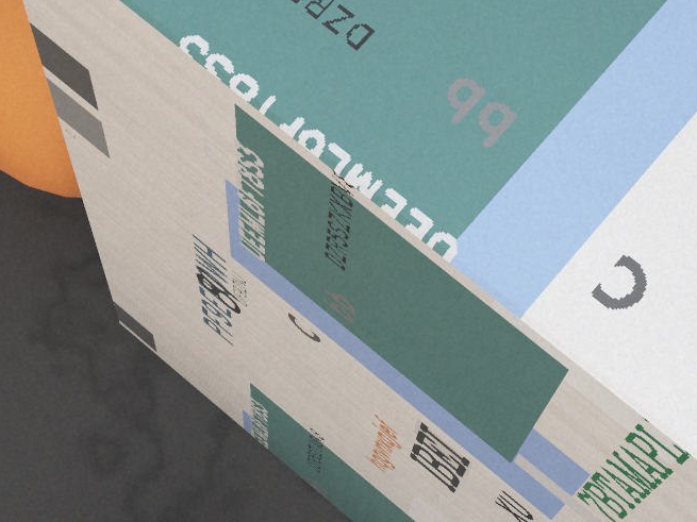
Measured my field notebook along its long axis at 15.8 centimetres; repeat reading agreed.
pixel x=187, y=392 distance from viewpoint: 42.1 centimetres
